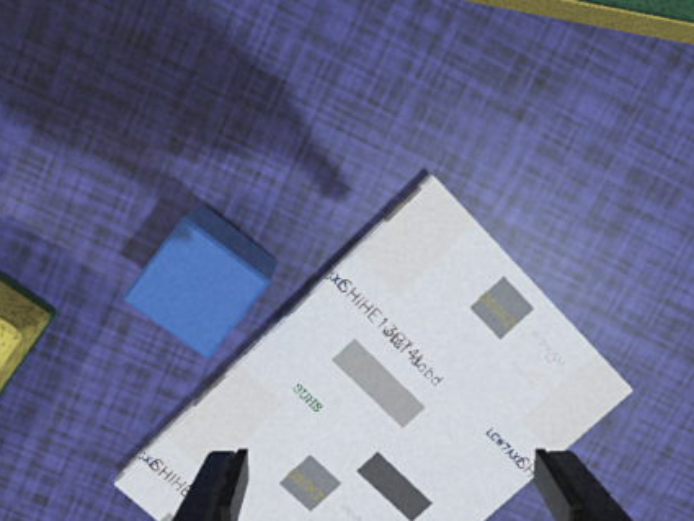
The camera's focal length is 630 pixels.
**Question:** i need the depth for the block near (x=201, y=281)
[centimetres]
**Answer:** 23.2 cm, roughly.

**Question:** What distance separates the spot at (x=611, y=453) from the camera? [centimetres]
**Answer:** About 29.4 cm.

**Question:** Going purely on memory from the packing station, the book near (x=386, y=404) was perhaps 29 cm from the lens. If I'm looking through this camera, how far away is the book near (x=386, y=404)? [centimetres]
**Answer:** 27.5 cm, roughly.

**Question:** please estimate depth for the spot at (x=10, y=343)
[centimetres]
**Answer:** Roughly 23.9 cm from the viewpoint.

